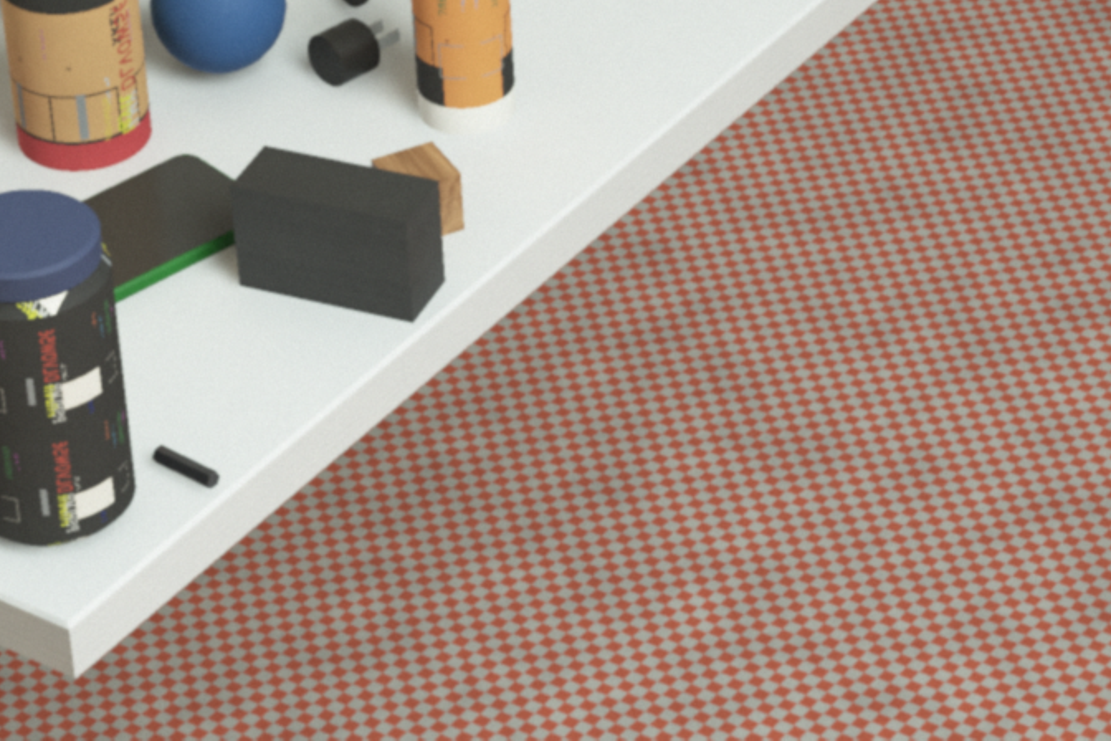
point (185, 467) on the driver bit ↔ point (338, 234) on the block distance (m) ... 0.14
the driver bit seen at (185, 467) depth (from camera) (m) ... 2.04
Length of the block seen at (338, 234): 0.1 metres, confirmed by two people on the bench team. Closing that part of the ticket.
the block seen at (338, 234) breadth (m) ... 0.07
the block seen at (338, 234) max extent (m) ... 0.1
